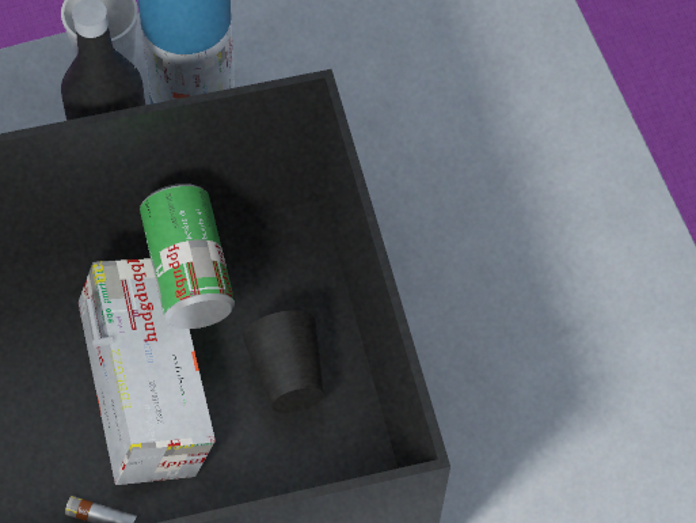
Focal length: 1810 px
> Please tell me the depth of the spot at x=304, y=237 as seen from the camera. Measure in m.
Approximately 1.81 m.
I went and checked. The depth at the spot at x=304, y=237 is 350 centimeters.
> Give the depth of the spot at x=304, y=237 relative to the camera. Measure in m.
3.5 m.
